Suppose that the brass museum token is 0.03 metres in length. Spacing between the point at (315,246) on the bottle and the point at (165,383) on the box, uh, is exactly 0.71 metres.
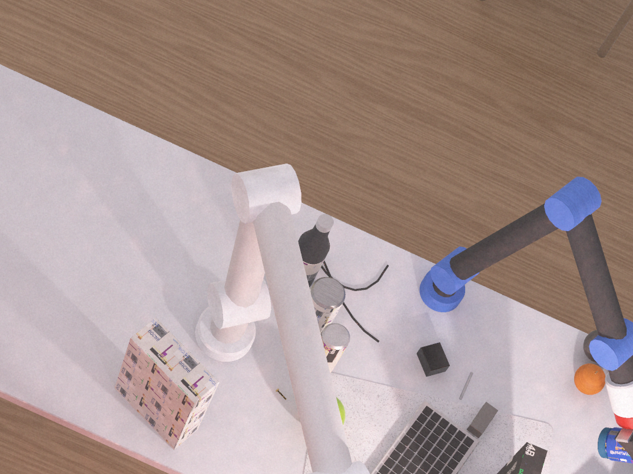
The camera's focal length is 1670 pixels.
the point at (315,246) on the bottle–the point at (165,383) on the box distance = 0.71 metres.
